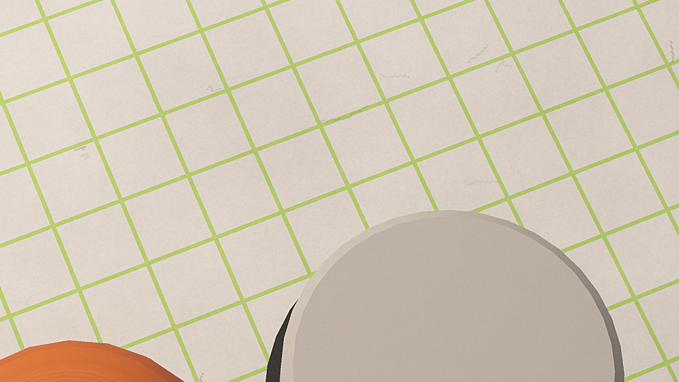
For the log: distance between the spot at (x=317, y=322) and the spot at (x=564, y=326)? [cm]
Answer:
Around 4.3 cm.
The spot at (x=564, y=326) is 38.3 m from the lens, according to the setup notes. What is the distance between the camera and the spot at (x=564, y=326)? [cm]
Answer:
That 38.3 m doesn't fit this picture. I'd estimate 38.3 cm.
